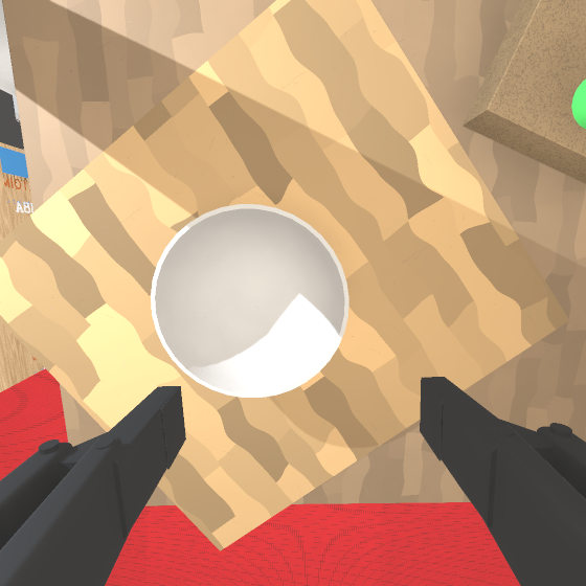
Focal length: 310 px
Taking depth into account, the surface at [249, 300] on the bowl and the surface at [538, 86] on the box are 26 centimetres apart.
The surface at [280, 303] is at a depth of 27 centimetres.
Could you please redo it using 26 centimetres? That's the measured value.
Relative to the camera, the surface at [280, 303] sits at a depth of 26 centimetres.
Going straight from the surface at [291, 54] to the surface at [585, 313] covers 32 centimetres.
